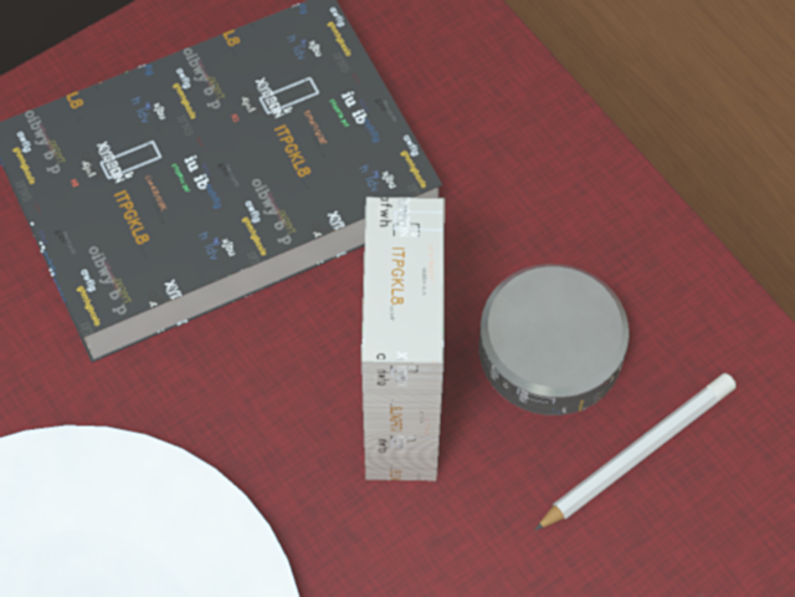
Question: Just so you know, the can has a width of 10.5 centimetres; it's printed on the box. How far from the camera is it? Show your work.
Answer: Real span ≈ 10.5 cm (your figure)
Edges: (480, 339), (627, 339)
Span in the image = 627 − 480 = 147 px
Focal length ≈ 1840 px
Depth = focal length × real span ÷ span in the image = 1840 × 10.5 ÷ 147 = 131.4 cm
